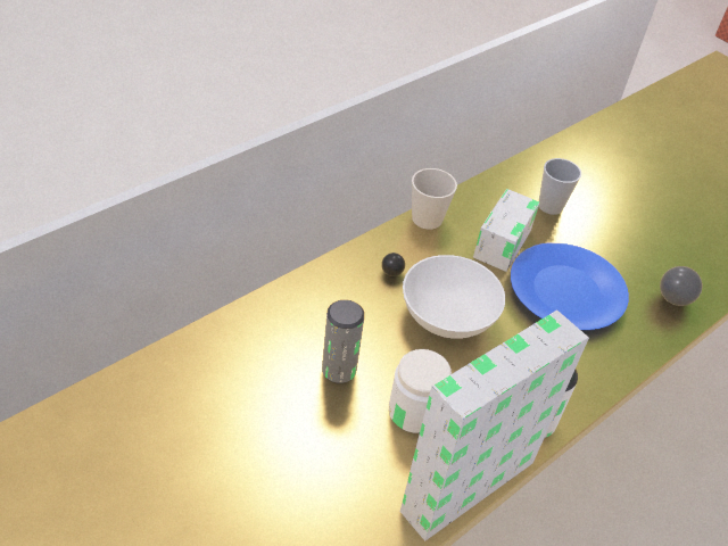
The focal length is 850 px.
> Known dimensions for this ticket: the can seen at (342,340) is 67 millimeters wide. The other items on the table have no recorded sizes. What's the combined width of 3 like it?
201 millimeters
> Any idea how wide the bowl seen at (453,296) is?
214 millimeters
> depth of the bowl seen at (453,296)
1882 millimeters
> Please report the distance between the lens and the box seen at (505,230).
1914 millimeters
